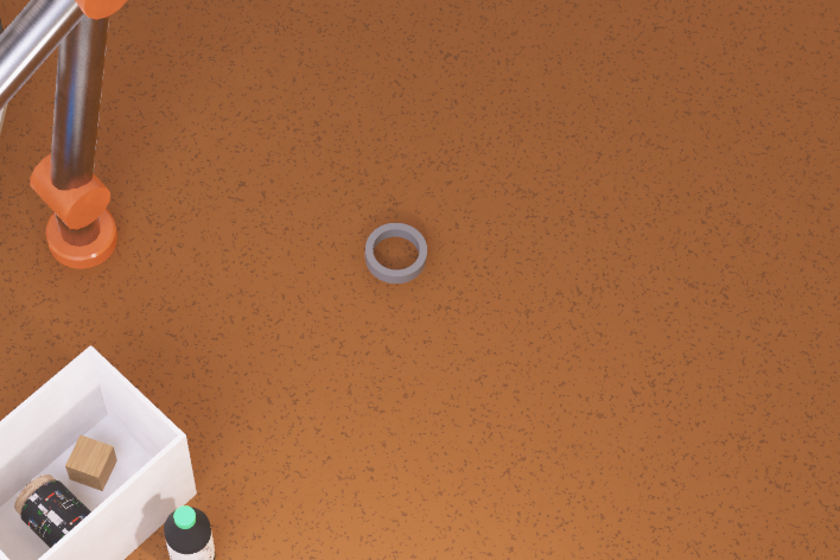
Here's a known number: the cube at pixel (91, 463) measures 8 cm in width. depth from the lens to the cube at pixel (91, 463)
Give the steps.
True size = 8.0 cm (as stated)
Opposite edges: (71, 453), (110, 471)
Apparent size = sqrt((110 - 71)^2 + (471 - 453)^2) = 43 px
Focal length ≈ 1700 px
Distance from the camera = focal length * true size / apparent size = 1700 * 8.0 / 43 = 316.3 cm
